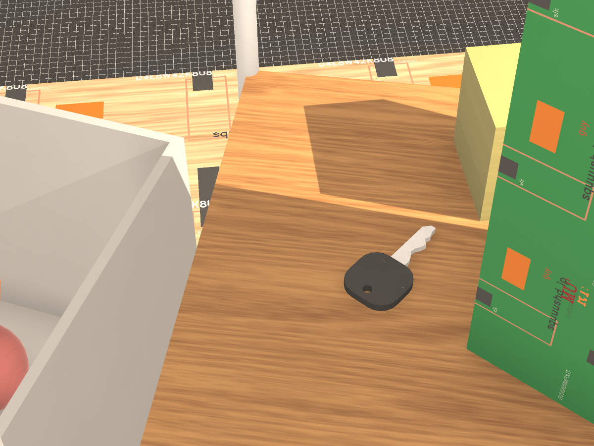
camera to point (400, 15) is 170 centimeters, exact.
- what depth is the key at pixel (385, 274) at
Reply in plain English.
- The depth is 31.5 centimeters.
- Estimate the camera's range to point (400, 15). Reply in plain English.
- It's 170 centimeters away.
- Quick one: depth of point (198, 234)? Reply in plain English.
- That's 64.6 centimeters.
